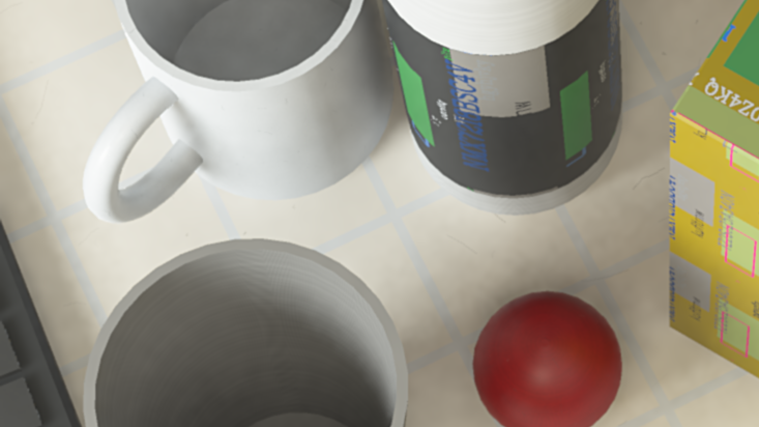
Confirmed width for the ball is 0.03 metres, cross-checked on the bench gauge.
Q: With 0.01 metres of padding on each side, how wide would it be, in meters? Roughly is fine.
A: 0.05 metres
